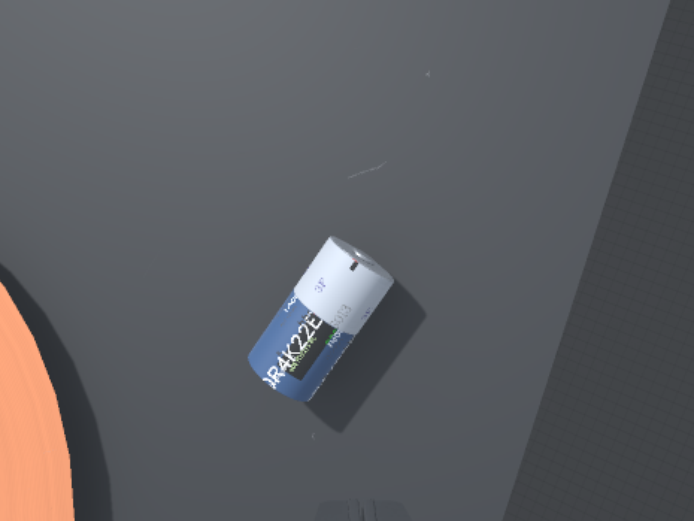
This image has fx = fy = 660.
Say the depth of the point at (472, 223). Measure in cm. 23 centimeters
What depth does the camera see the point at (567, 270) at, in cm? 22 centimeters
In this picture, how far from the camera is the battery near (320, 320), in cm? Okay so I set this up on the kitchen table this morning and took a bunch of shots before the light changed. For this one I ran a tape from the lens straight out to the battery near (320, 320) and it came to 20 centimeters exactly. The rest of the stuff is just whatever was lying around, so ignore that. 20 centimeters
